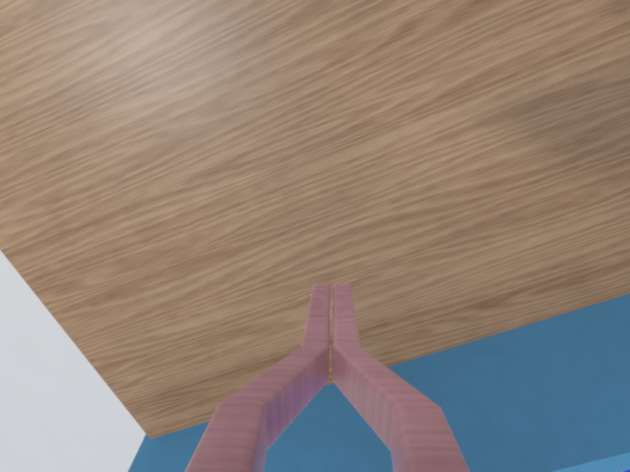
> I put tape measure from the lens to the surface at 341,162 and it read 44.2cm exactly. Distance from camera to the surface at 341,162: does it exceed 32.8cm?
Yes.
